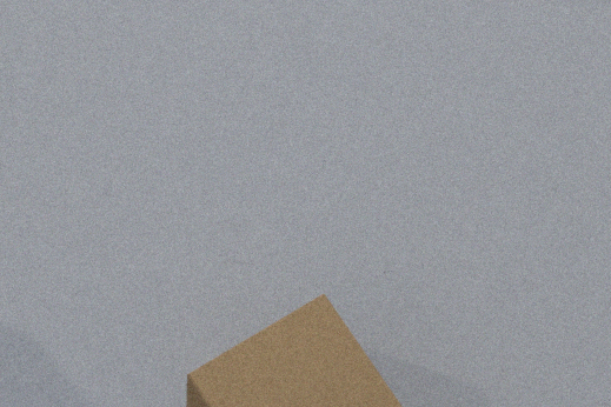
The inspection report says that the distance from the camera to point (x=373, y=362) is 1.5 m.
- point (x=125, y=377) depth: 1.5 m
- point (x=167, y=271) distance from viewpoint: 1.5 m
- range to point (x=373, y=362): 1.5 m
